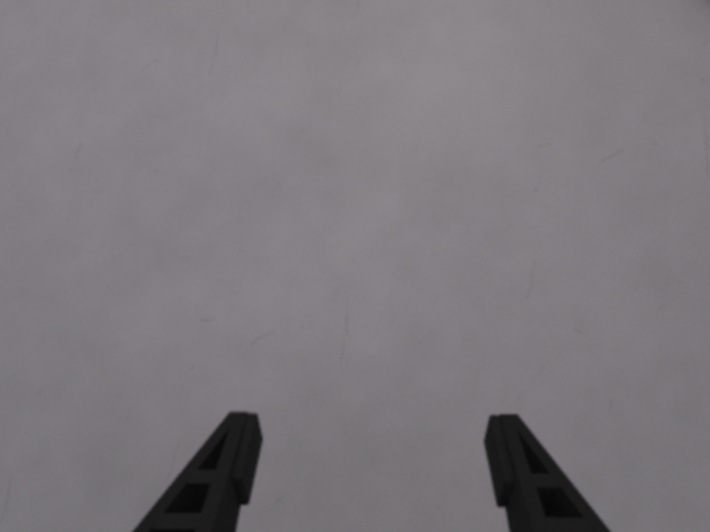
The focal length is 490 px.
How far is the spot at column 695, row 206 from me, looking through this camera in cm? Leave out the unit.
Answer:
17.6
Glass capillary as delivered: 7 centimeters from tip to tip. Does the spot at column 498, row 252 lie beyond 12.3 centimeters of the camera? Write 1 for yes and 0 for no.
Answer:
1
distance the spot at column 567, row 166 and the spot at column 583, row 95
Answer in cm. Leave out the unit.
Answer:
3.2
